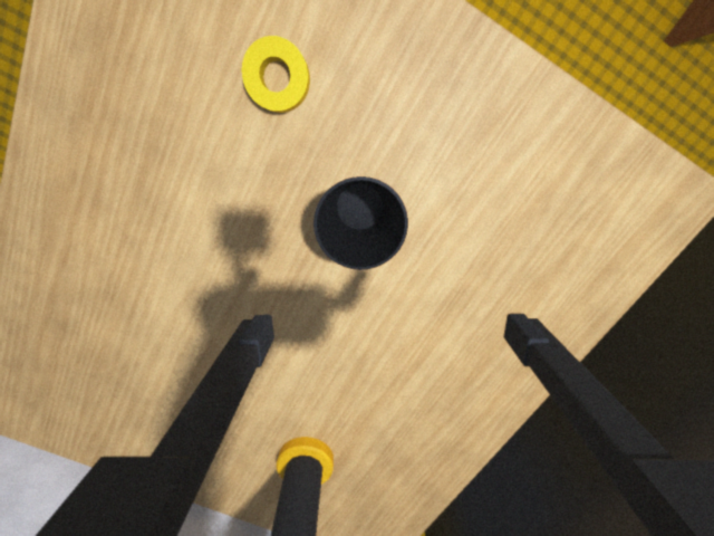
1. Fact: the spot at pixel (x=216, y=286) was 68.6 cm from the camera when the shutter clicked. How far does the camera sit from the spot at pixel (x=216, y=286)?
68.6 cm
